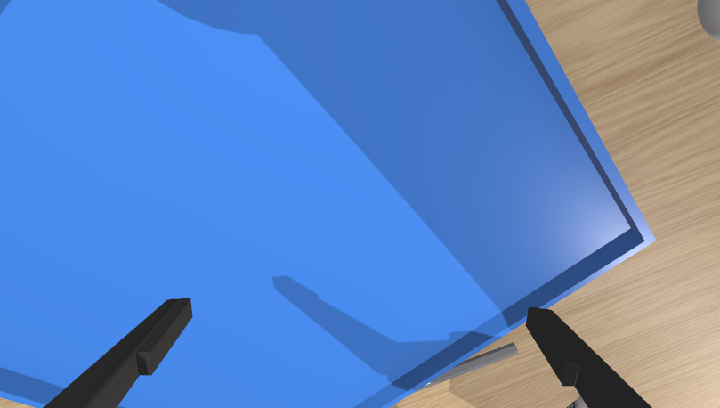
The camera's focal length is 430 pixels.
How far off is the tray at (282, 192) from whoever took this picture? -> 124 millimeters.
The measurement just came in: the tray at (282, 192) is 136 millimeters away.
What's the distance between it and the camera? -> 136 millimeters.
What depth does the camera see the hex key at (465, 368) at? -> 209 millimeters.
